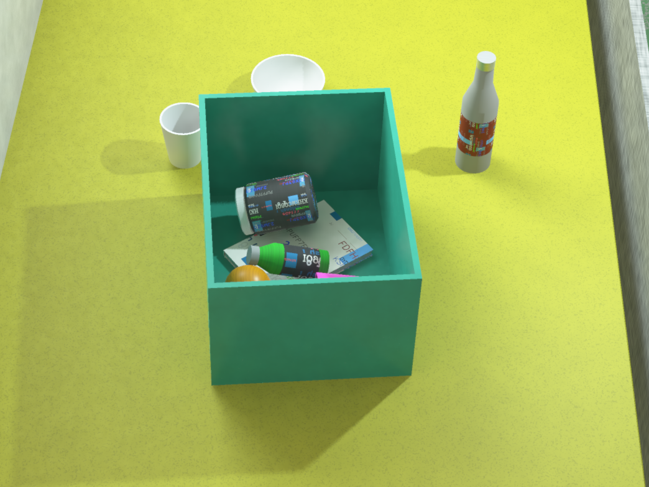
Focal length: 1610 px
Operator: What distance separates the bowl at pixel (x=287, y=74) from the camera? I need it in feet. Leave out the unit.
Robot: 9.3
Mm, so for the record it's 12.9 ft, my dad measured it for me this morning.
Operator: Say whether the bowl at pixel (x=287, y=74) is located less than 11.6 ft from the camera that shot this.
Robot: No
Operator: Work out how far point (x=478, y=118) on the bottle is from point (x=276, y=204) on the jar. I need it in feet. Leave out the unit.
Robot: 1.7
